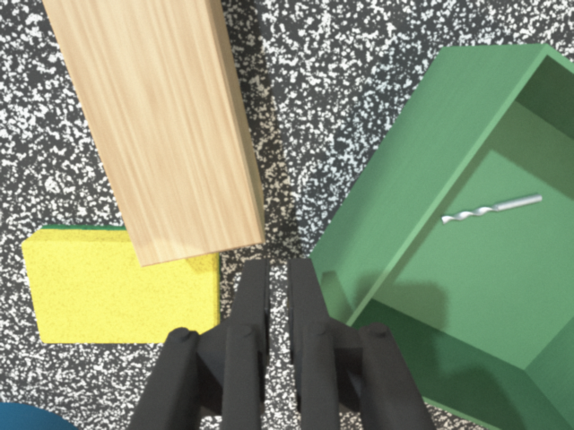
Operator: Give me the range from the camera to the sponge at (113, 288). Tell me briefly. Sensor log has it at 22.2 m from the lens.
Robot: Roughly 22.2 cm. The 22.2 m figure must have the wrong number or unit.
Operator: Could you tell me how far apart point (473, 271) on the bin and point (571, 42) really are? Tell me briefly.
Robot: roughly 13.7 cm
